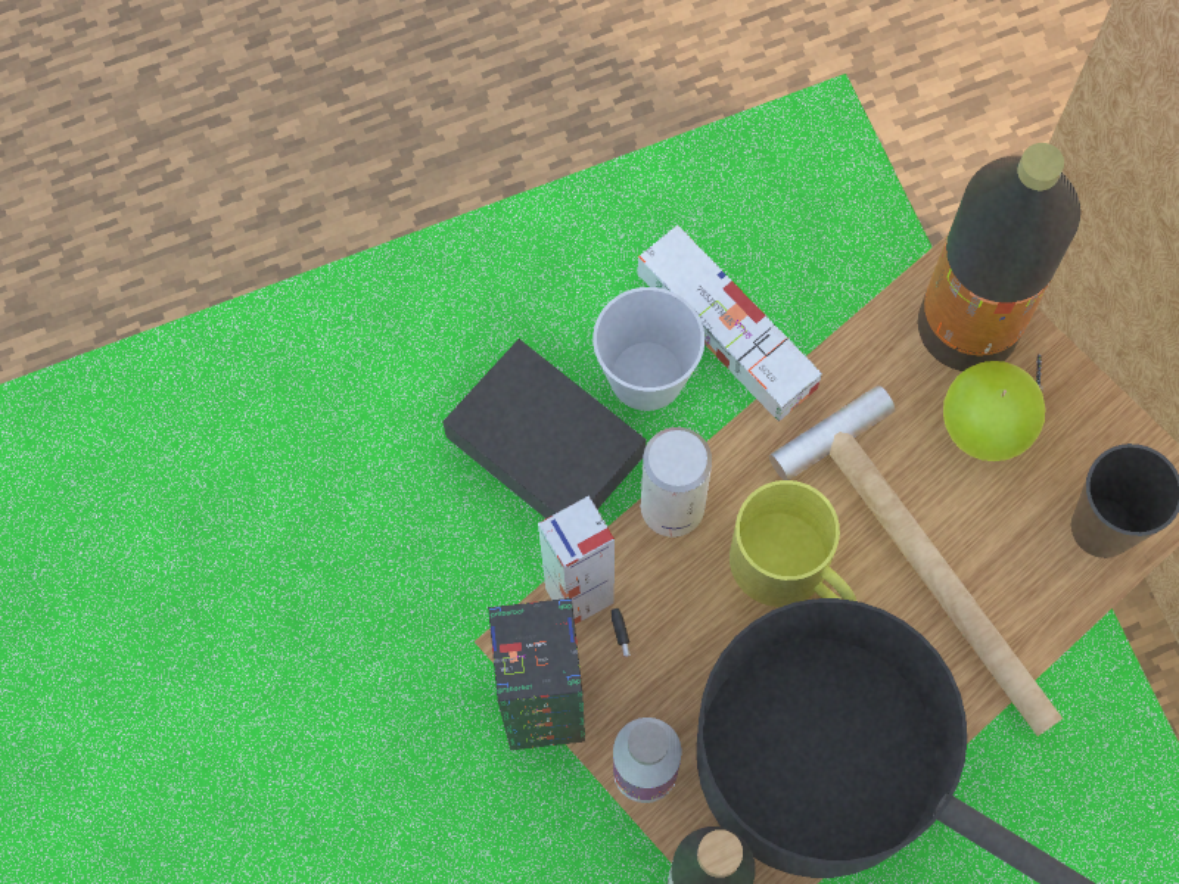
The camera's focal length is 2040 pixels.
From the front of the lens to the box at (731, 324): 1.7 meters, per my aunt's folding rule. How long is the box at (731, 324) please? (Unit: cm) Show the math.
Depth = 170.0 cm (from the question)
Edge pixels: (654, 245), (802, 400)
Span in pixels = sqrt((802 - 654)^2 + (400 - 245)^2) = 214 px
Physical span = depth * span in pixels / focal length = 170.0 * 214 / 2040 = 17.8 cm
